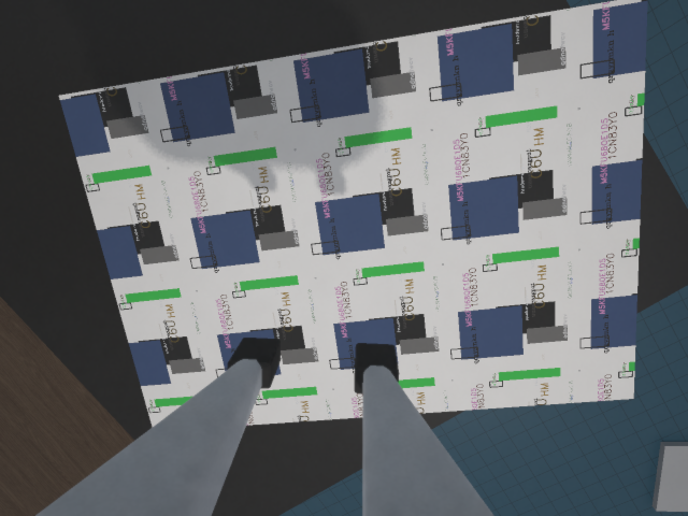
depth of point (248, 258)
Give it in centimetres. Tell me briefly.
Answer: The range from the camera to point (248, 258) is 23.4 cm.
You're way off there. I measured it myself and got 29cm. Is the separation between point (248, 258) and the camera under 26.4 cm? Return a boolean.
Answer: false
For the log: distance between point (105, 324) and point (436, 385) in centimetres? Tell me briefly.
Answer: Between point (105, 324) and point (436, 385), the distance is 25.5 cm.
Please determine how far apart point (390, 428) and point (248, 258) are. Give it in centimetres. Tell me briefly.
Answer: The direct distance between point (390, 428) and point (248, 258) works out to 21.4 cm.
